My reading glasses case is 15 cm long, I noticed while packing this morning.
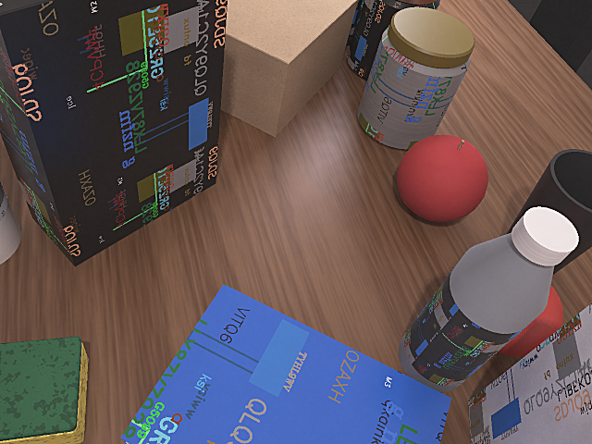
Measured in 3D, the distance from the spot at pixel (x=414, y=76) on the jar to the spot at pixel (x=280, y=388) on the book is 30.1 cm.
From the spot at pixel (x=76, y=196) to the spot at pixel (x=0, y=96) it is 7.8 cm.
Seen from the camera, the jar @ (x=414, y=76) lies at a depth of 47.1 cm.
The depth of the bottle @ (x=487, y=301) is 29.3 cm.
